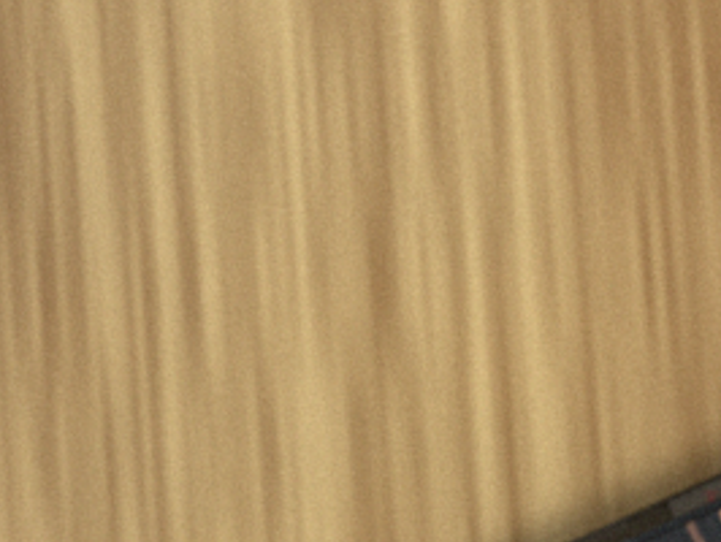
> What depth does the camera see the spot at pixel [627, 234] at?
I'd estimate 0.19 m.
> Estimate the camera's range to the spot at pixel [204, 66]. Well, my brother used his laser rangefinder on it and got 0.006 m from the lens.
Roughly 0.195 m. The 0.006 m figure must have the wrong number or unit.
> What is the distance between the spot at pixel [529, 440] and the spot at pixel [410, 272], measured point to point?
My estimate is 0.028 m.
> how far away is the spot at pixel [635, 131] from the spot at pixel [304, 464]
My estimate is 0.066 m.
